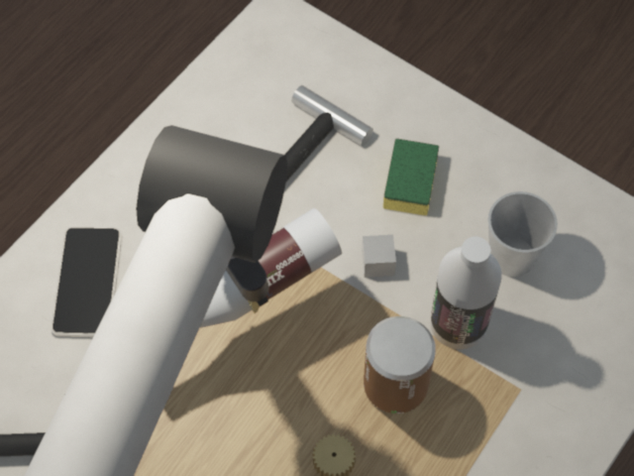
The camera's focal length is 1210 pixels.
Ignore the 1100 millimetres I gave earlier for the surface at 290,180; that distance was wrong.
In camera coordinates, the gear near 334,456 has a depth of 1336 millimetres.
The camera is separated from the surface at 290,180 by 1511 millimetres.
